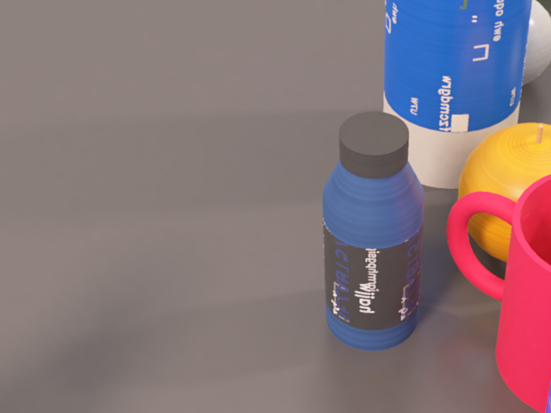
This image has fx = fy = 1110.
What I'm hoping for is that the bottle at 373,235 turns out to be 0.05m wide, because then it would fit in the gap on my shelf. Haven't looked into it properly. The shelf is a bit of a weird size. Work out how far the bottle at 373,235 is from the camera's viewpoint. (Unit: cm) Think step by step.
Actual size ~ 4.4 cm
Edge pixels: (323, 231), (422, 231)
Size in pixels = 422 - 323 = 99 px
Distance from the camera = focal length * actual size / size in pixels = 1110 * 4.4 / 99 = 49.3 cm
